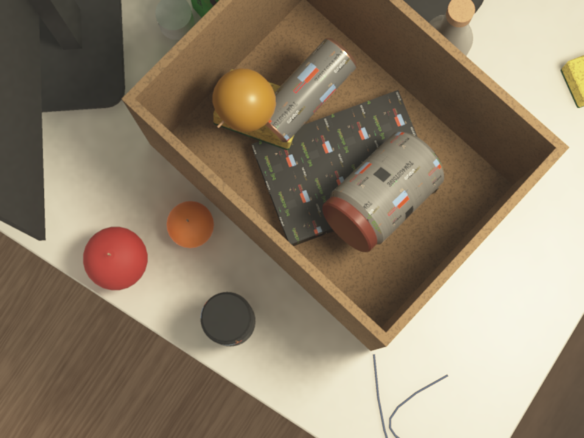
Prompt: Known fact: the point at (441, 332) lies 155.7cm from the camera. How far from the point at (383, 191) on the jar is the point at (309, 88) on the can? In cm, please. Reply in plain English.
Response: Straight line: 19cm.

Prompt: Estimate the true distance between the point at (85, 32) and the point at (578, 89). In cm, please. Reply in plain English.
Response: I get 81.3cm.

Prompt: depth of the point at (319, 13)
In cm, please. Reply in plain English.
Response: The camera is 163.6cm from the point at (319, 13).

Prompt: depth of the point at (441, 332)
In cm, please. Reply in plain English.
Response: The depth is 155.7cm.

